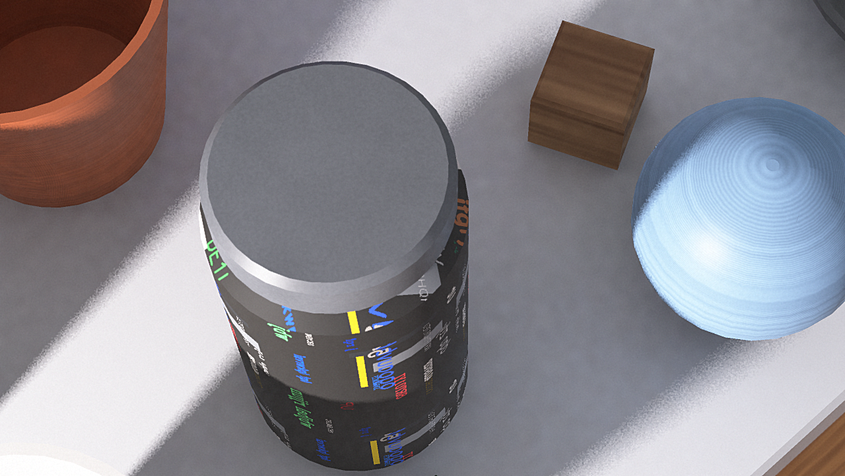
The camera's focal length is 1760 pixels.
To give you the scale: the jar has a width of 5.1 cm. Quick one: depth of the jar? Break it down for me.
True span ~ 5.1 cm (given)
Opposite edges: (210, 265), (468, 265)
Span in the image = 468 - 210 = 258 px
Depth = focal length * true span / span in the image = 1760 * 5.1 / 258 = 34.8 cm
